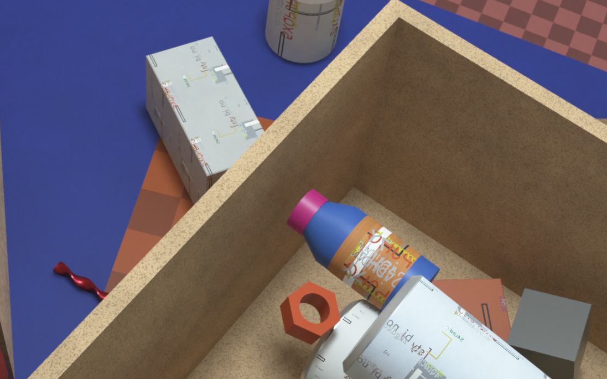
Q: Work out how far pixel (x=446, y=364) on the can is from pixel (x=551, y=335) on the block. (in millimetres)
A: Roughly 211 mm.
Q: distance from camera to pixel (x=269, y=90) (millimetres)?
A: About 1042 mm.
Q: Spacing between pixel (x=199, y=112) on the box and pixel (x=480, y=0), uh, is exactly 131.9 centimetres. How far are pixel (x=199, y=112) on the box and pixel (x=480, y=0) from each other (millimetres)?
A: Straight line: 1319 mm.
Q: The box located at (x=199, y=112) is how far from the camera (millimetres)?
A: Depth: 1017 mm.
